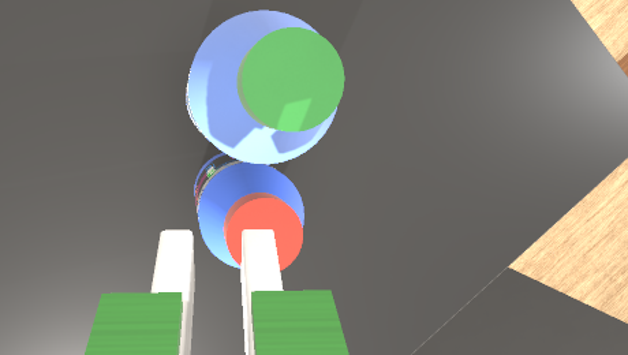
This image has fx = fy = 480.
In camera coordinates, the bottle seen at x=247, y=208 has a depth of 184 millimeters.
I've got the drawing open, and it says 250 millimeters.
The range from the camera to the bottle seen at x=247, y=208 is 250 millimeters.
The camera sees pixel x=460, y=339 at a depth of 1157 millimeters.
